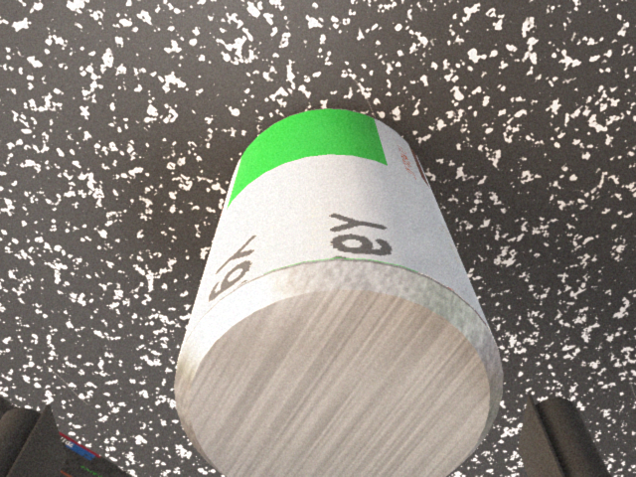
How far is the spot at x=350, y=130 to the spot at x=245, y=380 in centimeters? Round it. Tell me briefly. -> Looks like 9 centimetres.
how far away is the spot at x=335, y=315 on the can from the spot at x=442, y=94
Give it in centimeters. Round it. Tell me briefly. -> Just about 12 centimetres.
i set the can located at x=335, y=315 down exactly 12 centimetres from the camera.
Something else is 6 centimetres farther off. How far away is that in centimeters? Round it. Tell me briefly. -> It works out to 18 centimetres.
